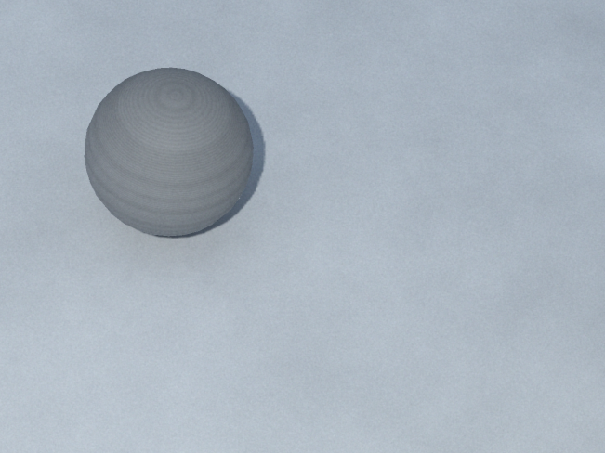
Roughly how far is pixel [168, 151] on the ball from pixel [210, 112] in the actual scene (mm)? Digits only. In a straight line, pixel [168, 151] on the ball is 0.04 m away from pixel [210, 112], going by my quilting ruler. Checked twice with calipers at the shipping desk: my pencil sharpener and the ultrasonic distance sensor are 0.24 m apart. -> 40
